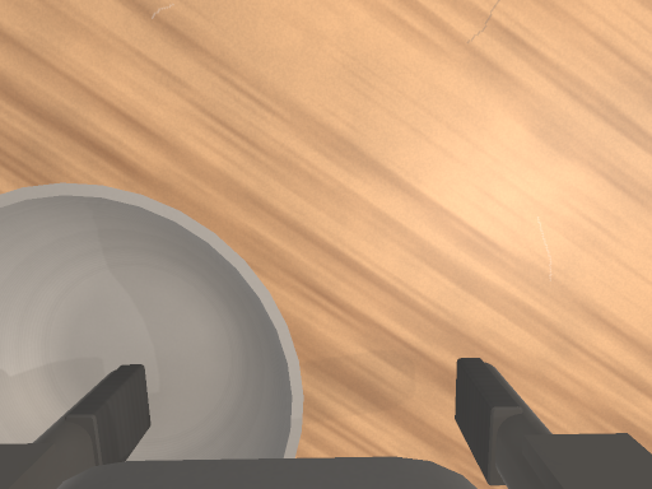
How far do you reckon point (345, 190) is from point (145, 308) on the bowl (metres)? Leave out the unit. 0.076
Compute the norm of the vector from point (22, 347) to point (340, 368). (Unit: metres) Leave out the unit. 0.104
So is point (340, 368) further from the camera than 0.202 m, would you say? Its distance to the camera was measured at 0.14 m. No.
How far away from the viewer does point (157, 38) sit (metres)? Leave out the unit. 0.125
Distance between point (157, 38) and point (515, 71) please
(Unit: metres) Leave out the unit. 0.112
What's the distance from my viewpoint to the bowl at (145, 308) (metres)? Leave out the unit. 0.134
